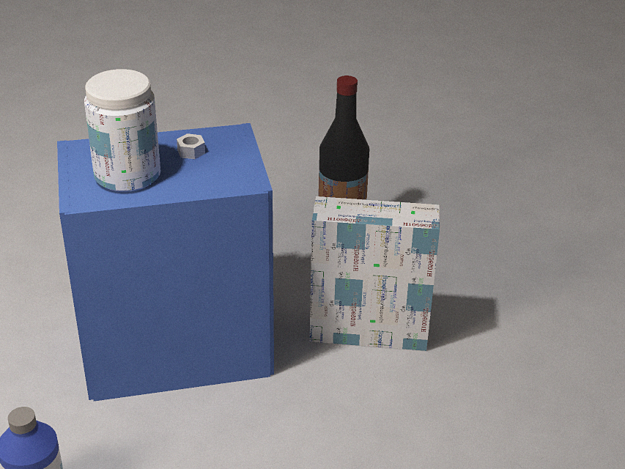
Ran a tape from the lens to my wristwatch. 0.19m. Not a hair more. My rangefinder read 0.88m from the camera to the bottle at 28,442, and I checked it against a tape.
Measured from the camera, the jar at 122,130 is 0.9m away.
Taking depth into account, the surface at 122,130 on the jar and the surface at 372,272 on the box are 0.31m apart.
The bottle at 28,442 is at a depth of 0.88m.
